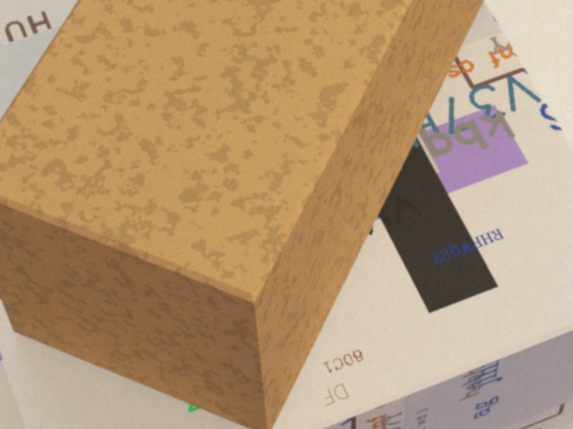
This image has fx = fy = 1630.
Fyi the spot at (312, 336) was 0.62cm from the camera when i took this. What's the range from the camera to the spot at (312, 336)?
0.62cm can't be right. It looks like about 26cm.

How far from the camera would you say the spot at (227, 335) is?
22.9cm.

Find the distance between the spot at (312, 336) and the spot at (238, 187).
4.3cm.

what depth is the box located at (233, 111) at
23.1cm.

